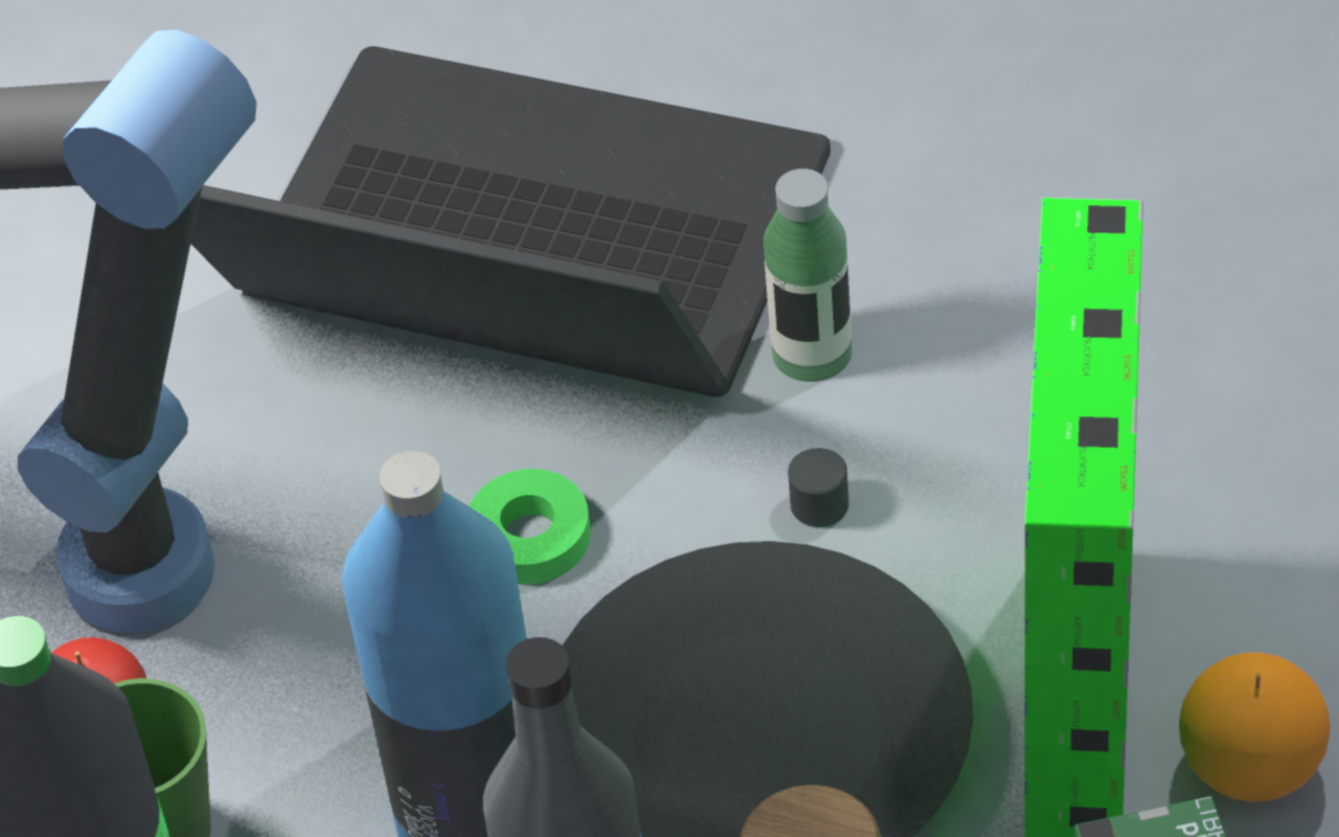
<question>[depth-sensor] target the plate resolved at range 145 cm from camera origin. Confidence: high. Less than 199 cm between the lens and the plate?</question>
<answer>yes</answer>
